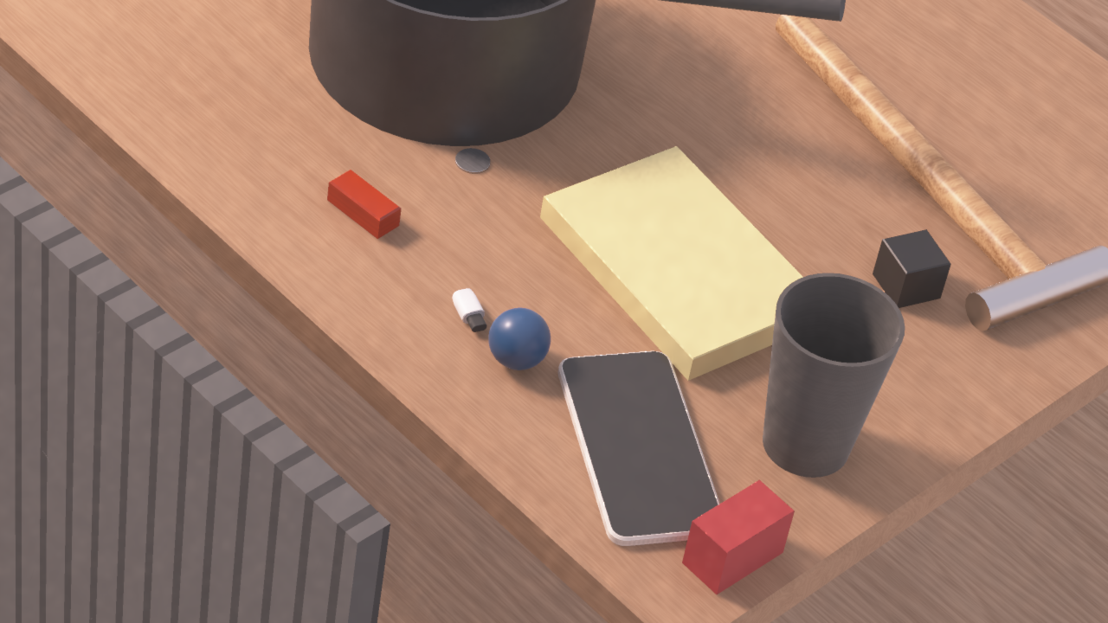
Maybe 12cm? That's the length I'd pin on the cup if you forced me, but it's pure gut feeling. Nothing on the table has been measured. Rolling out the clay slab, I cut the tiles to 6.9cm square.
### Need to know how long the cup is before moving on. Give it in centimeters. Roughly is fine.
13cm.

